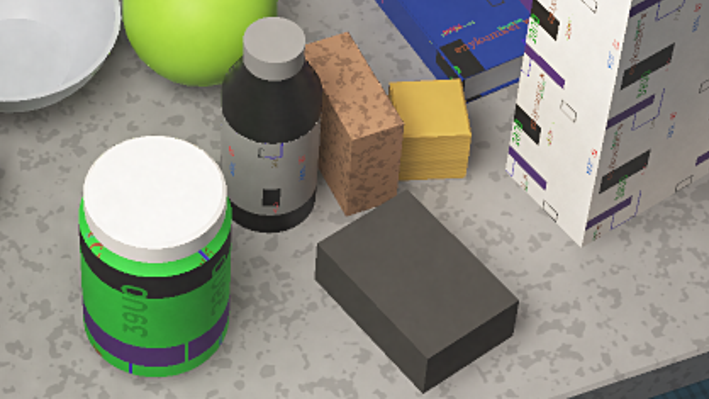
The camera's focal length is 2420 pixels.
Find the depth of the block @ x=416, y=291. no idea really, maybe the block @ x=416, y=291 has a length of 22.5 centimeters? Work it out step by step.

Physical size ≈ 9.0 cm
Endpoints: (353, 223), (479, 356)
Apparent size = √((479 - 353)² + (356 - 223)²) = 183 px
Depth = focal length × physical size / apparent size = 2420 × 9.0 / 183 = 119.0 cm
